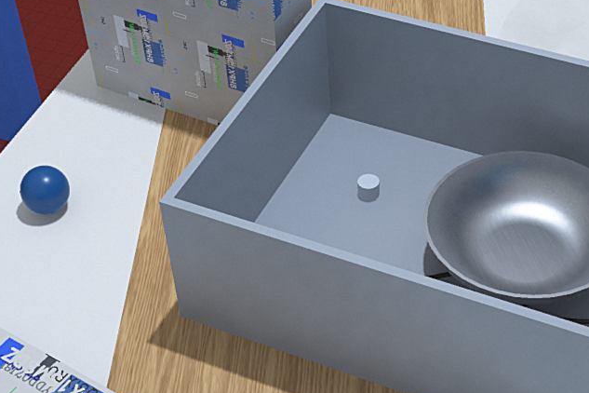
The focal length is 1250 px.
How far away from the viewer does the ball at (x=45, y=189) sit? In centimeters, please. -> 100.4
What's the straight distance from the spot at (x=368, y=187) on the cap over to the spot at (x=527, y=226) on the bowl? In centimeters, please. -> 13
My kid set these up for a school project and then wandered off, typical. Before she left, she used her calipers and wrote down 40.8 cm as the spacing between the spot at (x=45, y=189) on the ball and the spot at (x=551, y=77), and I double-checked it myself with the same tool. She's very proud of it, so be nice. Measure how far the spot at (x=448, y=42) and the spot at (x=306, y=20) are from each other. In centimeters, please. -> 11.5
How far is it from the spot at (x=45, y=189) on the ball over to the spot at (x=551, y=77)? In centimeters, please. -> 40.8
